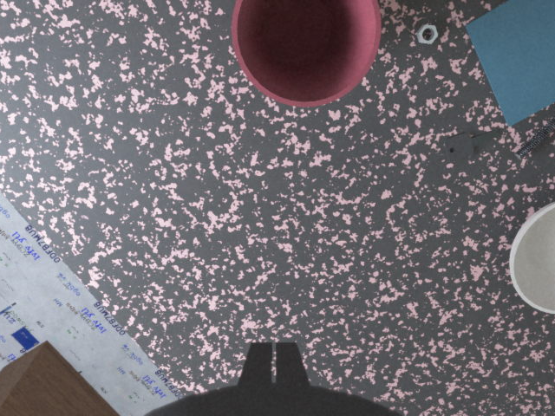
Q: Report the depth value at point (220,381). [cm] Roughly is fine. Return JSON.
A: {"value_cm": 48}
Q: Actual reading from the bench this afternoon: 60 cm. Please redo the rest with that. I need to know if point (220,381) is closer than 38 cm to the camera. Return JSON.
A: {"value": false}
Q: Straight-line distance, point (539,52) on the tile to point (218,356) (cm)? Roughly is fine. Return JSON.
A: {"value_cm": 47}
